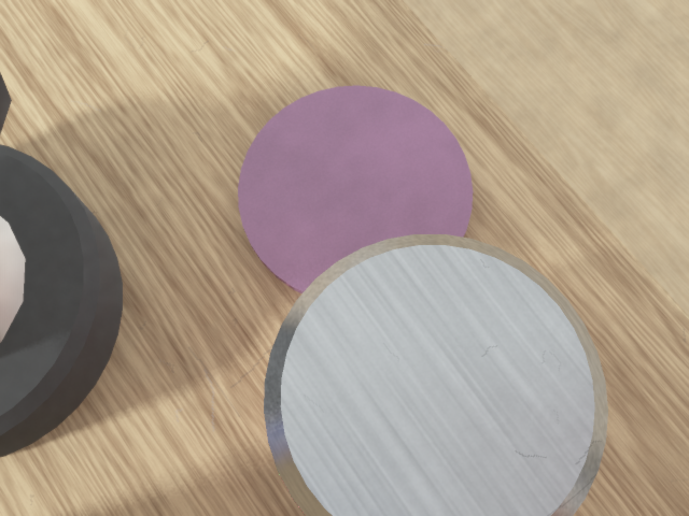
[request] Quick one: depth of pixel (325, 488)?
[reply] Approximately 0.161 m.
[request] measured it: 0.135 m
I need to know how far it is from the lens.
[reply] 0.135 m.
